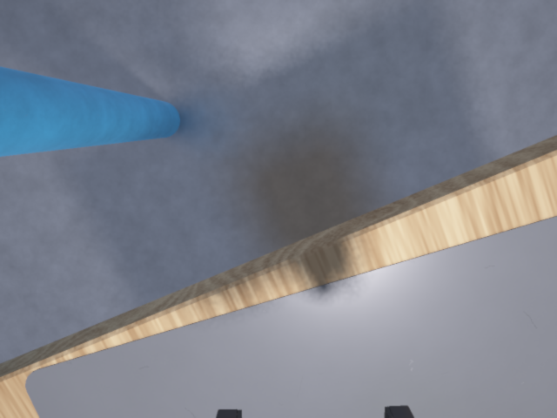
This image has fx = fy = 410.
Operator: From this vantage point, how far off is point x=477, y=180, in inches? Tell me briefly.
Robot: Point x=477, y=180 has a depth from the camera of 8.3 inches.
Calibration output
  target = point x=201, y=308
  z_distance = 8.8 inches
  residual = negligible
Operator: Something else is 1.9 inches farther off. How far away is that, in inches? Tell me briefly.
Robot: That comes to 10.7 inches.
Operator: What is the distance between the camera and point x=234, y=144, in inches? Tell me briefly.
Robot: Relative to the camera, point x=234, y=144 sits at a depth of 42 inches.
